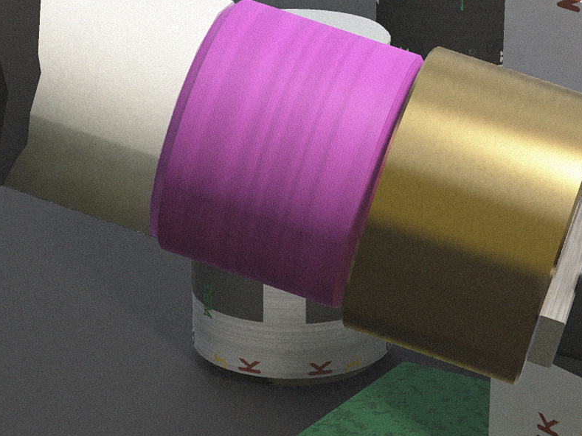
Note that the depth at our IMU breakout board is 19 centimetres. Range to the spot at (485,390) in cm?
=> around 77.4 centimetres
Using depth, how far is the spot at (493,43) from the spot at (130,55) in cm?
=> around 49.7 centimetres
